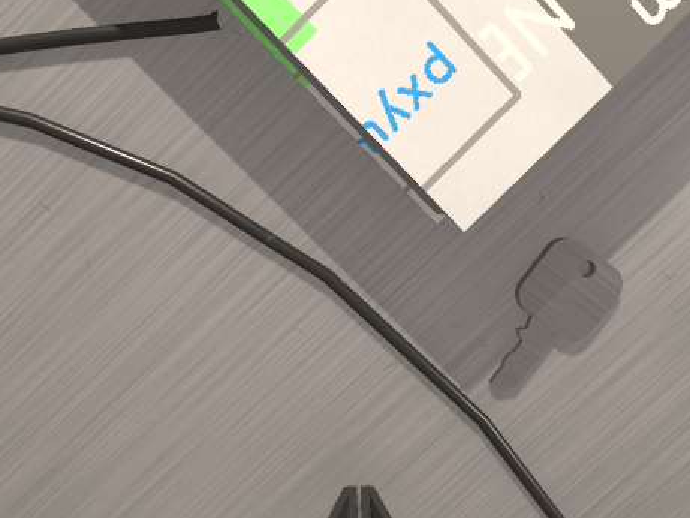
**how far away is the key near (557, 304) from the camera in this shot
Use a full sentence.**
In camera coordinates, the key near (557, 304) has a depth of 12.1 cm.

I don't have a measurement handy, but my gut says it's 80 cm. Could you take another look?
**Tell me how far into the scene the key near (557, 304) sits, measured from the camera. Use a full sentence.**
The scene depth at the key near (557, 304) is 12.1 cm.

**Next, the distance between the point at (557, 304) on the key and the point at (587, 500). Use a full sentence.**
Going straight from the point at (557, 304) on the key to the point at (587, 500) covers 5.2 cm.

